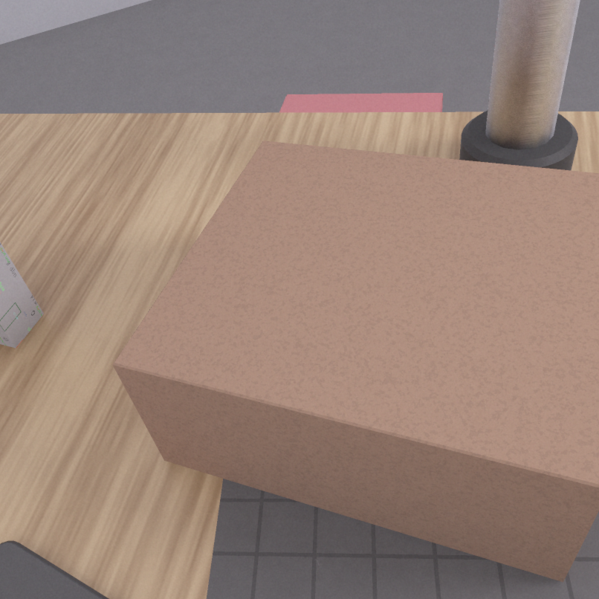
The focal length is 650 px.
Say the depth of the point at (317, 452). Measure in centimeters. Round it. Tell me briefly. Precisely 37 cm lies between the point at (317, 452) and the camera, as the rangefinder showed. From what you told me, 37 cm.
